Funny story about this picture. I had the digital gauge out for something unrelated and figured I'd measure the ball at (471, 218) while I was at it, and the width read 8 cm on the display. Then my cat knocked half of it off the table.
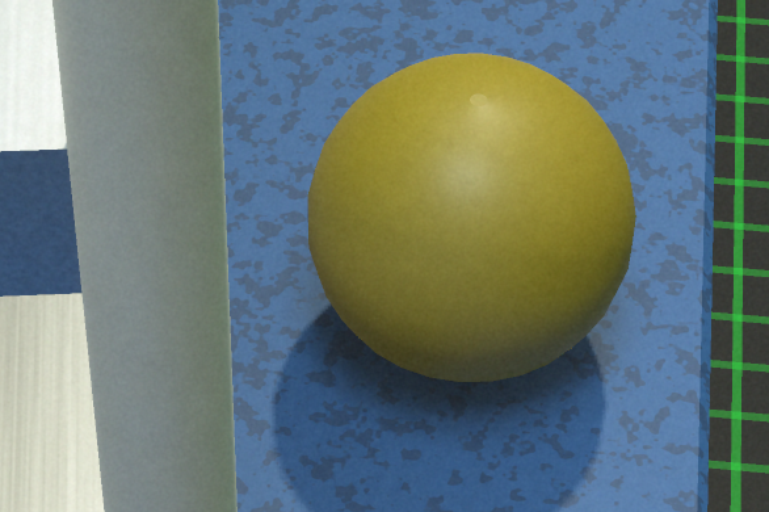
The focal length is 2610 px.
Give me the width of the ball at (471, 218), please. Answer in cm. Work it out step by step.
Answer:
Real size = 8.0 cm, as given
No estimate is needed, so the answer is 8.0 cm.
